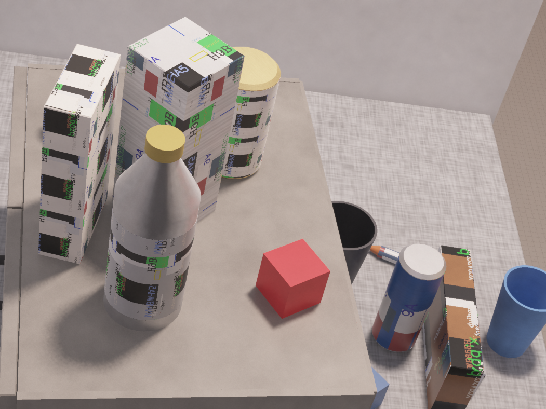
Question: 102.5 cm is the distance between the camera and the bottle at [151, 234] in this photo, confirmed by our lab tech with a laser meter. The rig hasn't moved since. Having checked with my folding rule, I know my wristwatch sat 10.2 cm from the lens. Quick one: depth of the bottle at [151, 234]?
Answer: 102.5 cm

